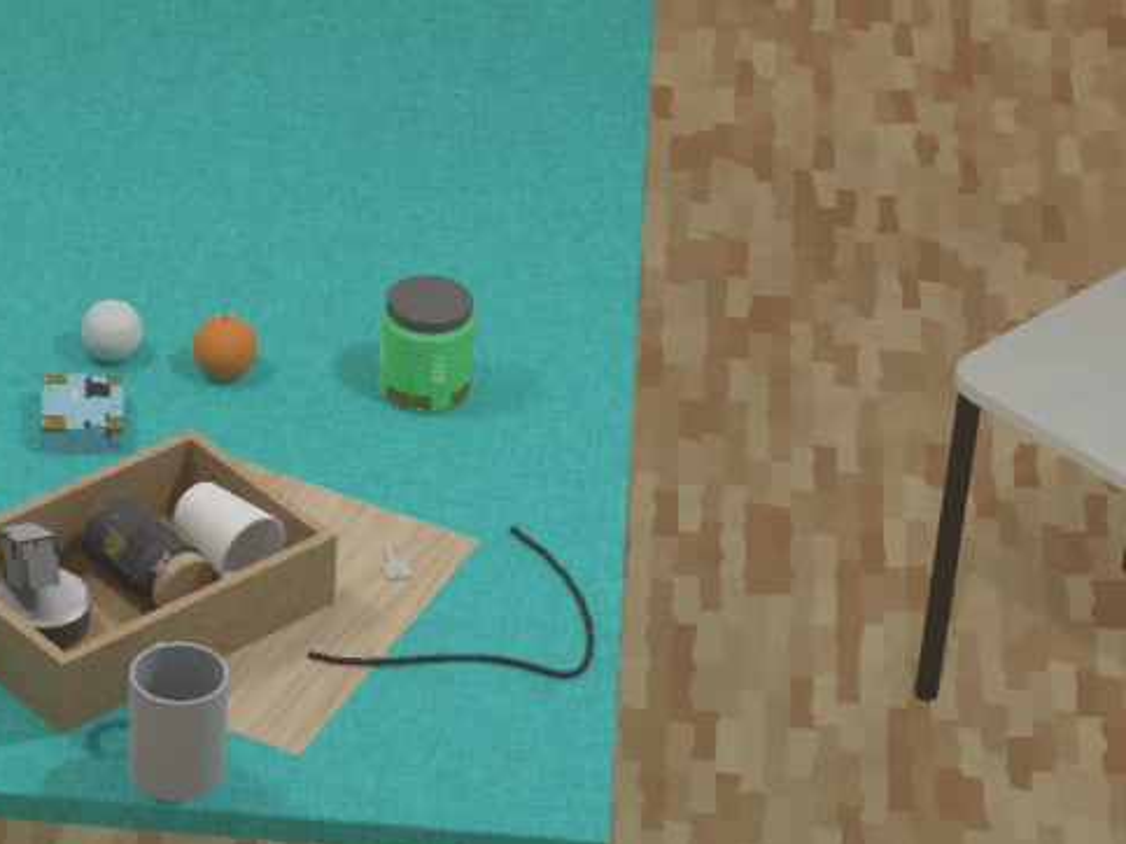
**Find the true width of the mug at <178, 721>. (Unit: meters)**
0.08

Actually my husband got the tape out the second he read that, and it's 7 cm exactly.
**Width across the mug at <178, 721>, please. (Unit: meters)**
0.07

